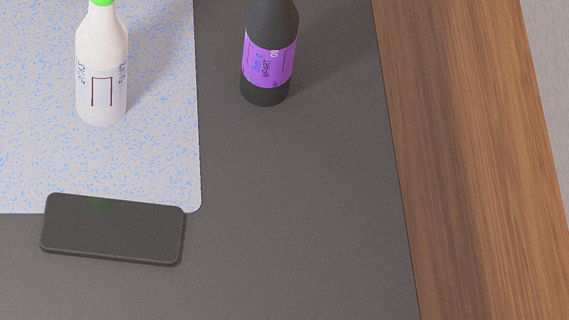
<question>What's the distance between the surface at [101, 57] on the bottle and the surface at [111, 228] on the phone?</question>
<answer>Roughly 0.2 meters</answer>
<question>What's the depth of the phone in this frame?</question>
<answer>Roughly 2.22 meters</answer>
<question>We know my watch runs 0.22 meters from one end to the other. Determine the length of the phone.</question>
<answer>Roughly 0.16 meters</answer>
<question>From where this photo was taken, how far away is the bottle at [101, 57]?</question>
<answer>Roughly 2.2 meters</answer>
